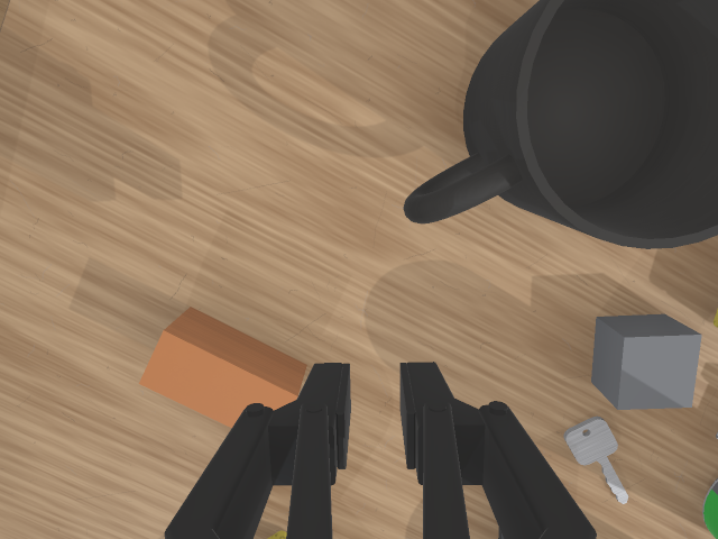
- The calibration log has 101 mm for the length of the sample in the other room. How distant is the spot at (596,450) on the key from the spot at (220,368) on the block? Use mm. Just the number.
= 190
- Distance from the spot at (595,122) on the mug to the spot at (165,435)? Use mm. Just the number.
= 254
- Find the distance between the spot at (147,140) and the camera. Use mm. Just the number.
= 209
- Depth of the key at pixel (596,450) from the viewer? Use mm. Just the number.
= 239
